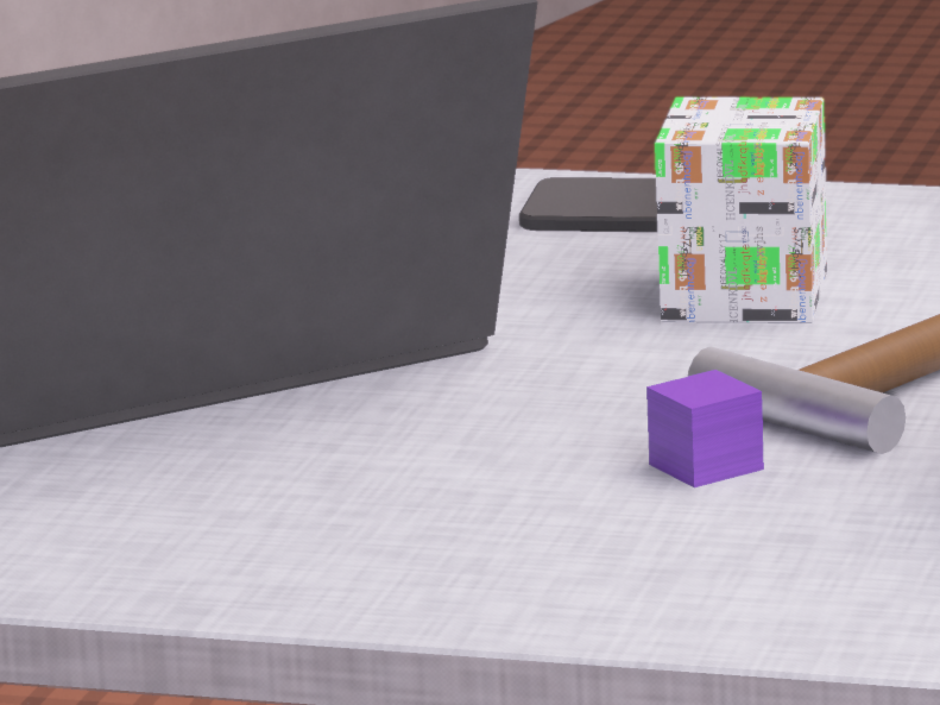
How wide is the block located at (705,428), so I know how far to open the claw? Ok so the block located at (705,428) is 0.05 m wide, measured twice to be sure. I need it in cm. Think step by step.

Real size = 5.0 cm (your figure)
No estimate is needed, so the answer is 5.0 cm.
